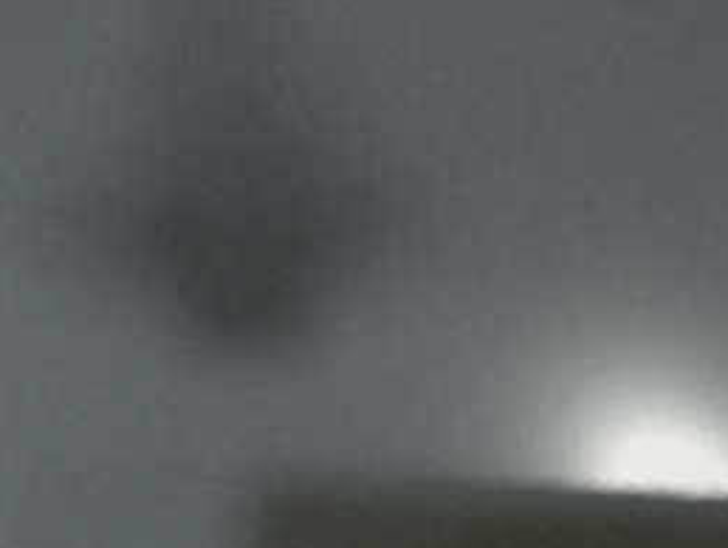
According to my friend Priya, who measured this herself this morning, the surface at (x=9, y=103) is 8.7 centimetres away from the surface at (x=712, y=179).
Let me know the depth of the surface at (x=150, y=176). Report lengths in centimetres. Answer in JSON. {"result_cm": 11.6}
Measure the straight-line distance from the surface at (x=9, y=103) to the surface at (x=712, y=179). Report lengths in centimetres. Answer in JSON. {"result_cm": 8.7}
